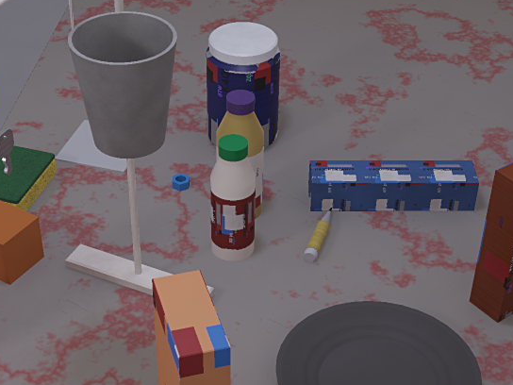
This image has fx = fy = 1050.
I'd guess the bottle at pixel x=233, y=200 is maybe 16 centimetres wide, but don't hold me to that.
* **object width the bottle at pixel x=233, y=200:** 4.5 centimetres
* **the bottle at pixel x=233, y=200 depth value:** 107.1 centimetres
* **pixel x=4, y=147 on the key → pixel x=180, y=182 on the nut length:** 43.4 centimetres
